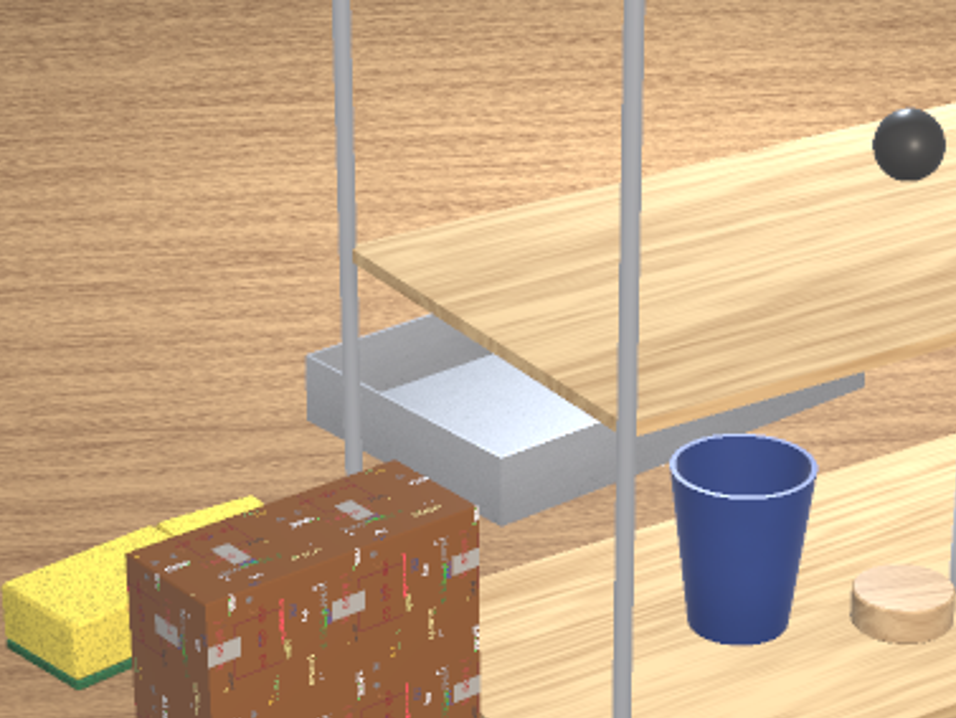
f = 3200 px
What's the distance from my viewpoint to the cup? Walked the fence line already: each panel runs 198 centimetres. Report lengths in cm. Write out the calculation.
True size ≈ 6.7 cm
Edges: (678, 540), (802, 540)
Size in the image = 802 − 678 = 124 px
Distance = focal length × true size ÷ size in the image = 3200 × 6.7 ÷ 124 = 172.9 cm
